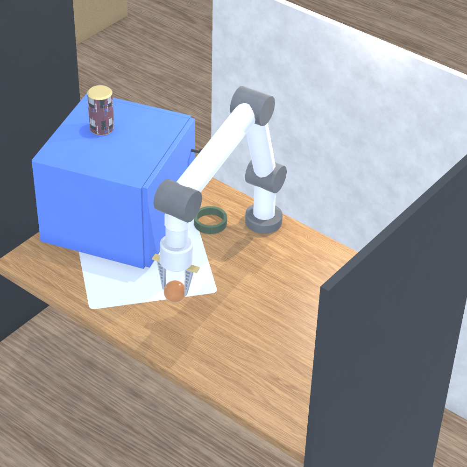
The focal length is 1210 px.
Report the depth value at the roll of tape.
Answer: 11 feet
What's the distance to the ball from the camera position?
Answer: 9.9 feet
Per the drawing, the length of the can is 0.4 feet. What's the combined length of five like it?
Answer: 2 feet
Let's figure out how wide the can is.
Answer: 0.2 feet
